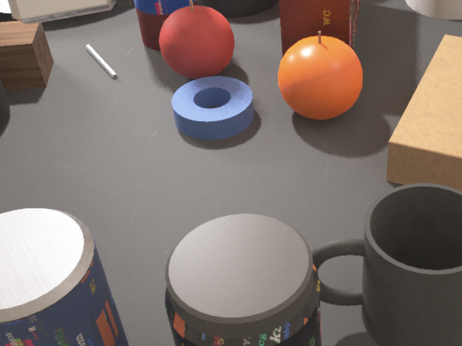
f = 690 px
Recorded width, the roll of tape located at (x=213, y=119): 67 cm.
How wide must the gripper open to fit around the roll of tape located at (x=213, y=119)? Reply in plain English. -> About 67 millimeters, going by the photo. Is 67 cm a typo?
